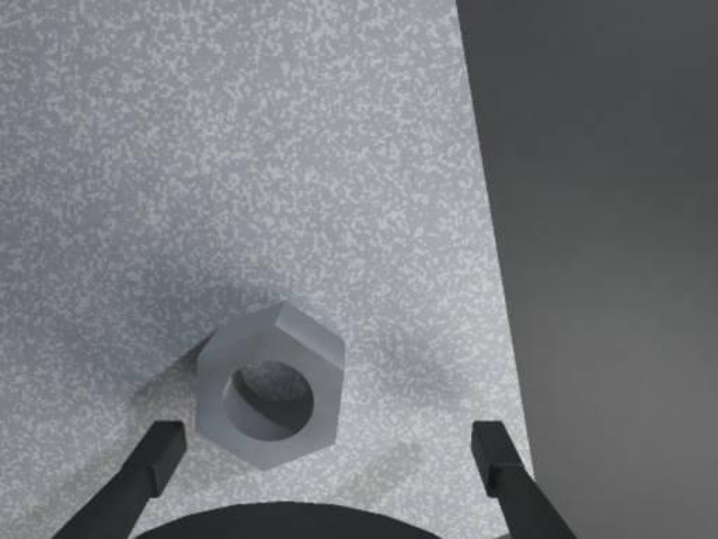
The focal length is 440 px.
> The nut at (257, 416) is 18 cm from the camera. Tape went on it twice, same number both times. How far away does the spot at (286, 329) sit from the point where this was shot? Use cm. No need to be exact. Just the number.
16
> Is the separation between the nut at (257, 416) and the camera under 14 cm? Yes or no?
no
